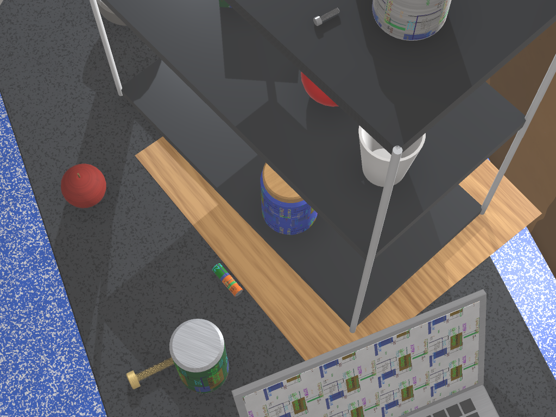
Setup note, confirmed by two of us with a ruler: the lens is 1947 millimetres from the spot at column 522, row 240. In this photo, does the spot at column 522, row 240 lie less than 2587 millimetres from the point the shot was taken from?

Yes.

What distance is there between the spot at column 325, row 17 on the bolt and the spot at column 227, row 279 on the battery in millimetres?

I get 529 millimetres.

